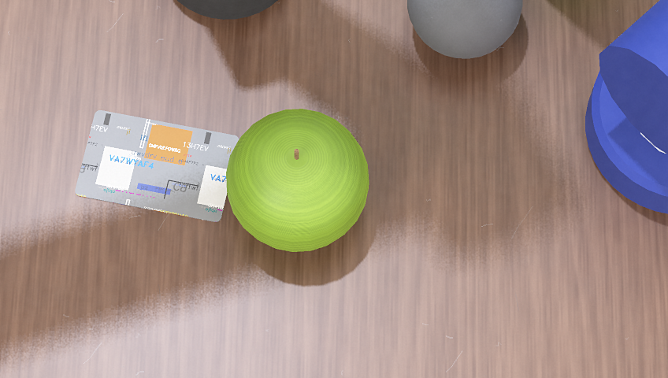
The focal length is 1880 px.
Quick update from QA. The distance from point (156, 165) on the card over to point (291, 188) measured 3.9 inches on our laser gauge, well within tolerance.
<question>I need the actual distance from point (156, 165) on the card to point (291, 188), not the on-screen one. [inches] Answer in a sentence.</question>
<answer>Measured point to point, point (156, 165) on the card and point (291, 188) are 3.9 inches apart.</answer>
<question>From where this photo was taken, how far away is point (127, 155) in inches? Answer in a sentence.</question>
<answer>The depth at point (127, 155) is 37.7 inches.</answer>
